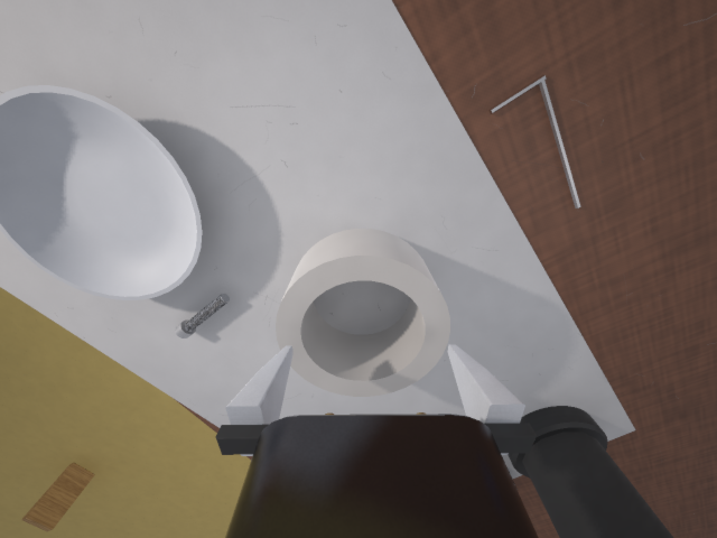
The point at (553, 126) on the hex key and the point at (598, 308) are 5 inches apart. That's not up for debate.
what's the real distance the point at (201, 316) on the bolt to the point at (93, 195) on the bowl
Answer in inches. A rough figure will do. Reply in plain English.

In the real scene, the point at (201, 316) on the bolt and the point at (93, 195) on the bowl are separated by 3 inches, point to point.

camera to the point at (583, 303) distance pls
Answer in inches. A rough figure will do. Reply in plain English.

The depth of the point at (583, 303) is 7 inches.

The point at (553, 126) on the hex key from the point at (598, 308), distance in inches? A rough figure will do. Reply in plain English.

The Euclidean distance from the point at (553, 126) on the hex key to the point at (598, 308) measures 5 inches.

